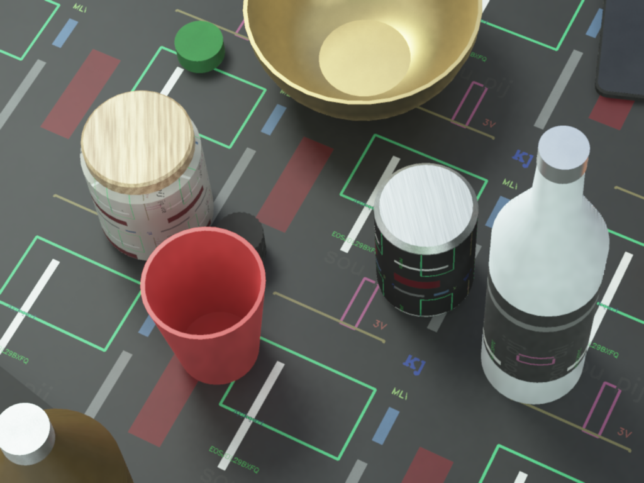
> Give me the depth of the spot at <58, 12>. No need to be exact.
143 cm.
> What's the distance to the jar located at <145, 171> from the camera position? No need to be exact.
122 cm.
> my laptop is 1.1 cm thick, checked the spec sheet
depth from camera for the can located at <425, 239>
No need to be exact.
119 cm.
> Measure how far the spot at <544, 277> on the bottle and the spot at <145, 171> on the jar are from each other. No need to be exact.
31 cm.
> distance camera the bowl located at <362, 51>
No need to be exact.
140 cm.
